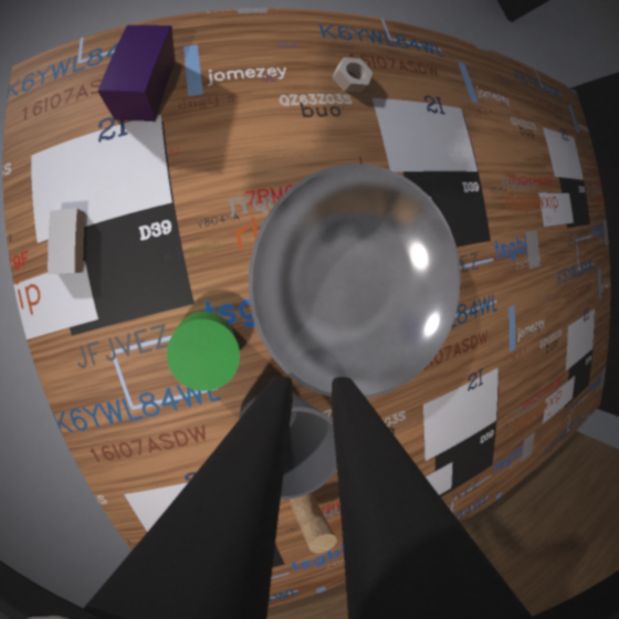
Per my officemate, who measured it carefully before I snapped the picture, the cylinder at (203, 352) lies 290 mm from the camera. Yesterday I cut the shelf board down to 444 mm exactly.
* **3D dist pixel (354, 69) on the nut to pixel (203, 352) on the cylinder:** 404 mm
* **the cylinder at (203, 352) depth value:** 290 mm
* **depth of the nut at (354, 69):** 347 mm
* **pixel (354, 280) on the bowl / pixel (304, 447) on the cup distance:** 206 mm
